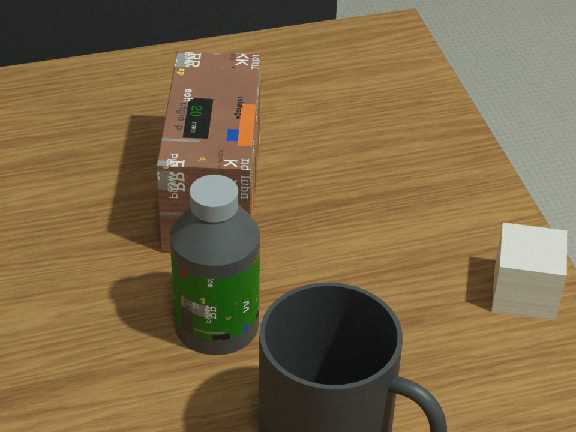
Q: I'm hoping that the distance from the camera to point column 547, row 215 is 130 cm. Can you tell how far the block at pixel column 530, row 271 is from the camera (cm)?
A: roughly 88 cm
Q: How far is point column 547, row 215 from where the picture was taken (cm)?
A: roughly 200.7 cm
